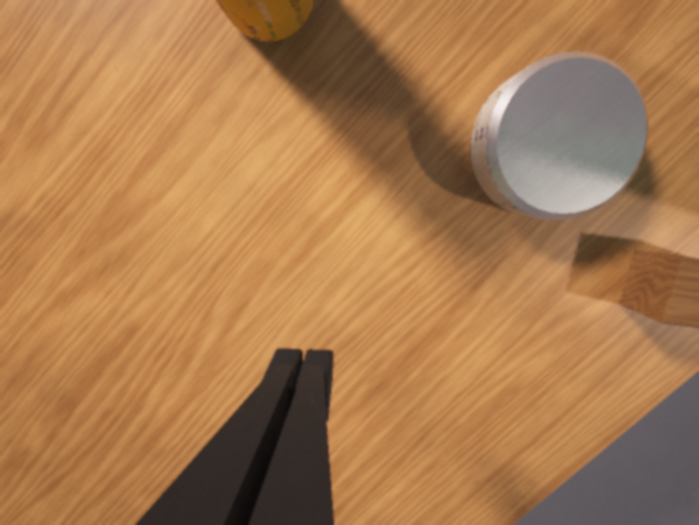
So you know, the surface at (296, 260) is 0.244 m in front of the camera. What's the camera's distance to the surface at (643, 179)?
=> 0.234 m
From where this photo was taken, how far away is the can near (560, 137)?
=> 0.196 m
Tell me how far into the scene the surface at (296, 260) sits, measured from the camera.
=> 0.244 m
